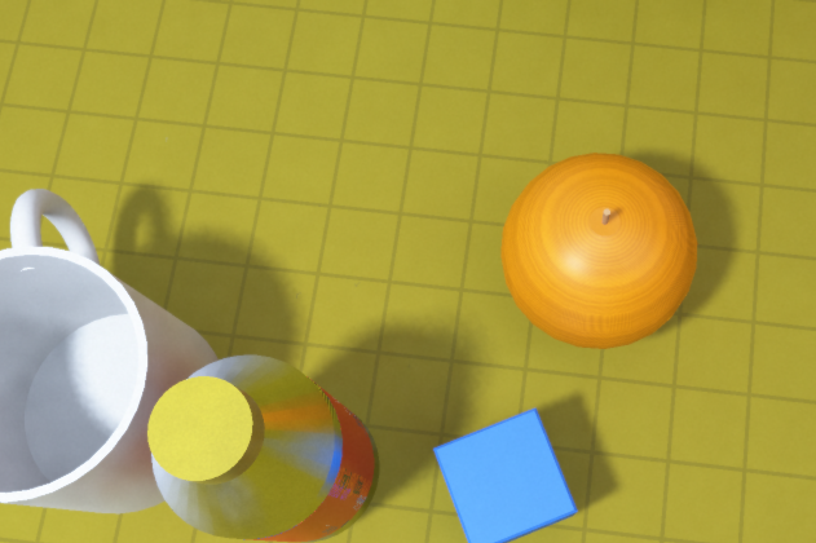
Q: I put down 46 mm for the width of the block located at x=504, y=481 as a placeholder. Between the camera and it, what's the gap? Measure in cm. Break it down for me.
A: Physical size ≈ 4.2 cm
Opposite edges: (454, 501), (556, 461)
Size in the image = √((556 - 454)² + (501 - 461)²) = 110 px
Focal length ≈ 970 px
Distance = focal length × physical size / size in the image = 970 × 4.2 / 110 = 37.0 cm
